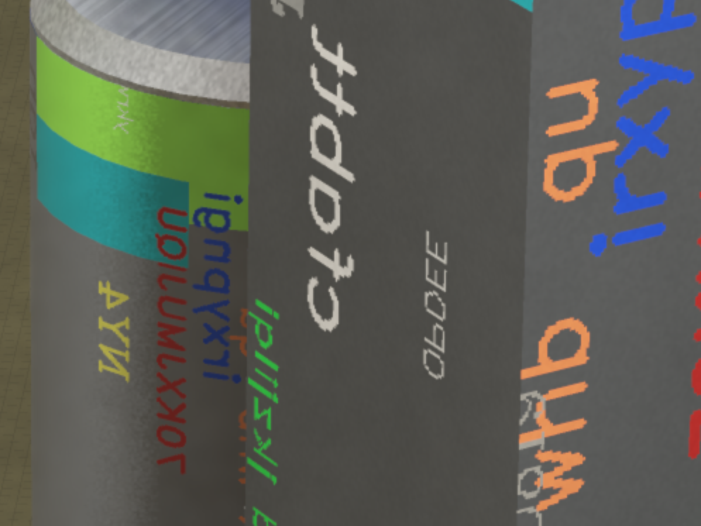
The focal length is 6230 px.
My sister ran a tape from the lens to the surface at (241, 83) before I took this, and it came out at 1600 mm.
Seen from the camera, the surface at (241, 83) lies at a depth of 1600 mm.
